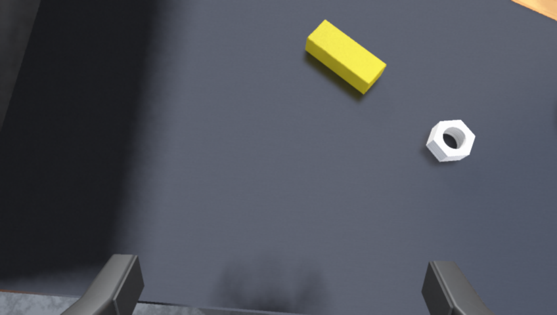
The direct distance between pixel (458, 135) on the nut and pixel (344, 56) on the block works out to 12 centimetres.
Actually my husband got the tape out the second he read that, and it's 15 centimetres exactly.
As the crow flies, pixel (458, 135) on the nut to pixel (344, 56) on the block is 15 centimetres.
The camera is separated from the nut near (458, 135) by 41 centimetres.
